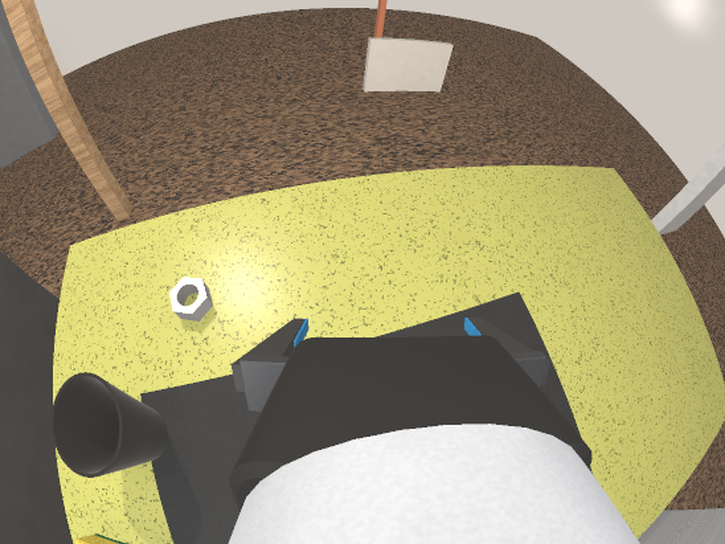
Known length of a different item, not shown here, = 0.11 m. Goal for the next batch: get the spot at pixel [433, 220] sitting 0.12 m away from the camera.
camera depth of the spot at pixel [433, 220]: 0.38 m.
